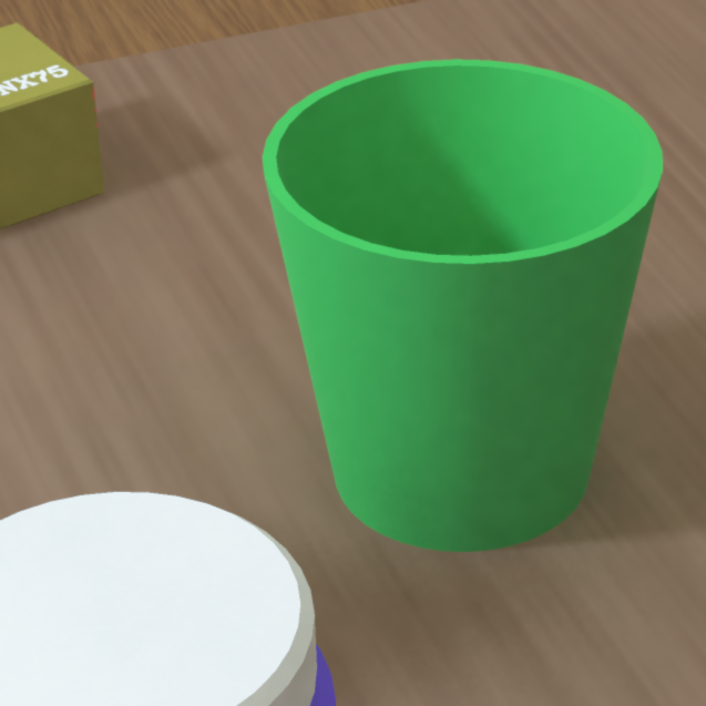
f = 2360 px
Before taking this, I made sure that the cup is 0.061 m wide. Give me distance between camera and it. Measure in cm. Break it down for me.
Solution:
True size = 6.1 cm (as stated)
Edge pixels: (284, 261), (620, 341)
Size in the image = √((620 - 284)² + (341 - 261)²) = 345 px
Distance from the camera = focal length × true size / size in the image = 2360 × 6.1 / 345 = 41.7 cm
